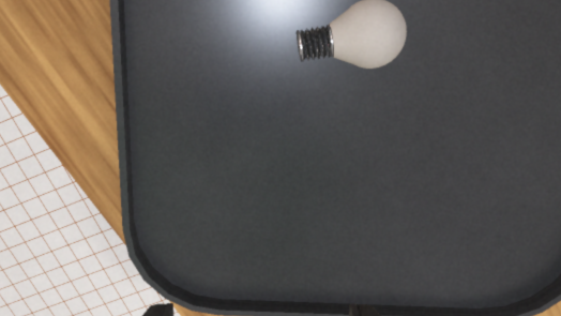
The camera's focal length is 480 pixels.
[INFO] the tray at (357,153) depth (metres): 0.205
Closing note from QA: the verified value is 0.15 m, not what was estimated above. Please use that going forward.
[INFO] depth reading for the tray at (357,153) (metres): 0.15
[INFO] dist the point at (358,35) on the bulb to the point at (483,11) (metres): 0.042
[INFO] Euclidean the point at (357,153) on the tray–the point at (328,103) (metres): 0.019
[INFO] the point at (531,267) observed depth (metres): 0.167
